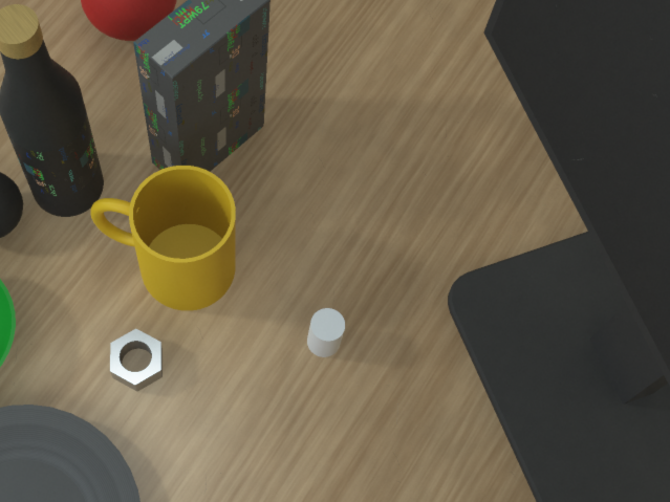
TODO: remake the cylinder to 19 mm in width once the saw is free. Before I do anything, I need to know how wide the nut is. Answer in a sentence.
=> The width of the nut is 39 mm.
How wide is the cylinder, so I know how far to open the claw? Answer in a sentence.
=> The width of the cylinder is 25 mm.
